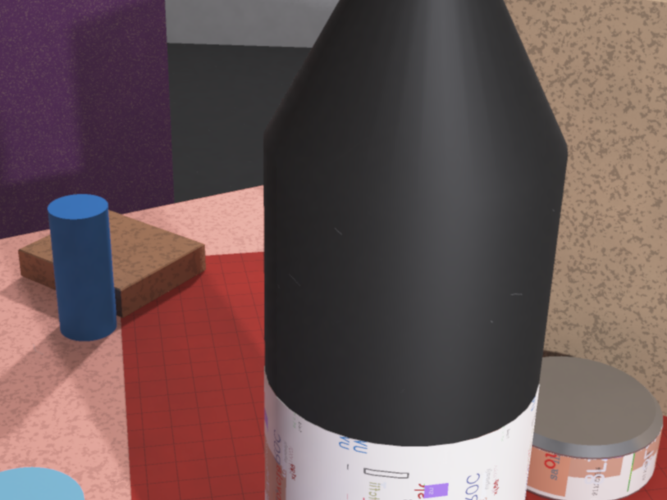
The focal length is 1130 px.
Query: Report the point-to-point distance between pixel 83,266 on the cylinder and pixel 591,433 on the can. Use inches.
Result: about 11.6 inches
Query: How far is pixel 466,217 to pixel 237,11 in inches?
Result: about 148.4 inches
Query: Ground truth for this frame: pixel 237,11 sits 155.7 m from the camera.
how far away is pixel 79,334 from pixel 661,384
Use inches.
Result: about 12.9 inches
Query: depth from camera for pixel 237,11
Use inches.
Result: Roughly 155.7 inches. The 155.7 m figure must have the wrong number or unit.
